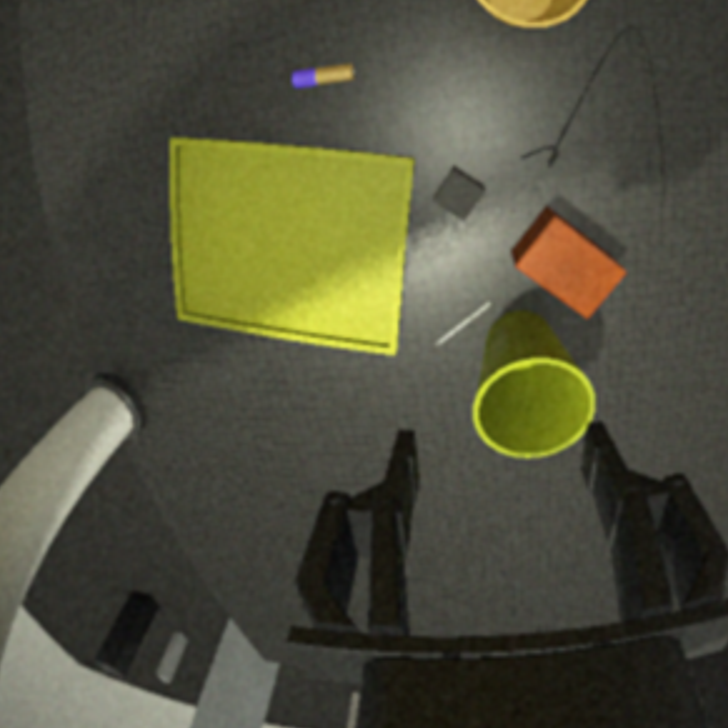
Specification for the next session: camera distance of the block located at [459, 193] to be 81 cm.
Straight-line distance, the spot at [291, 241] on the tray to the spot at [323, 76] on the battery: 14.9 cm.
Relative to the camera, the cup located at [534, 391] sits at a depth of 42.4 cm.
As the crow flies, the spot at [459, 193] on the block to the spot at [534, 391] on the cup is 18.8 cm.
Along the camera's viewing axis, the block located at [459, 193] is 35.9 cm out.
